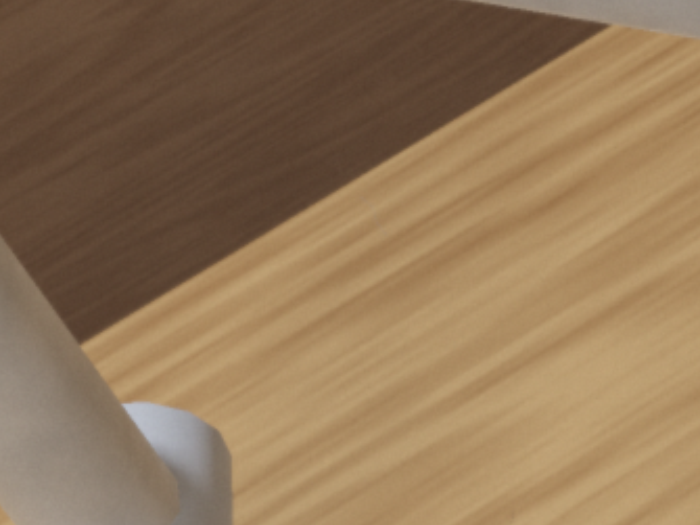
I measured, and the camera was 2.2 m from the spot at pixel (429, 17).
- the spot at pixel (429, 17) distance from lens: 2.2 m
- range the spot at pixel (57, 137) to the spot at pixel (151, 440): 0.7 m
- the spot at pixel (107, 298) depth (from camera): 2.2 m
